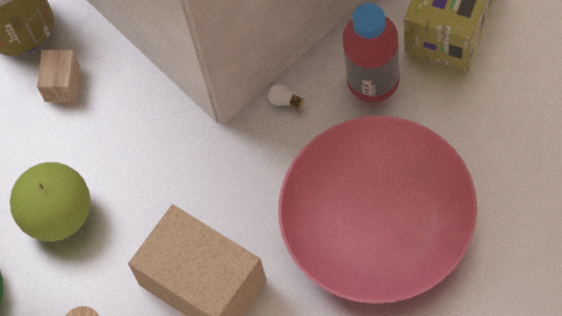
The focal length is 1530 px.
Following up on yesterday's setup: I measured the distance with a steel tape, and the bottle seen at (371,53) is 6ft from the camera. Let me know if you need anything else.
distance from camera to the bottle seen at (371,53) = 6ft.
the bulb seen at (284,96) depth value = 6ft.
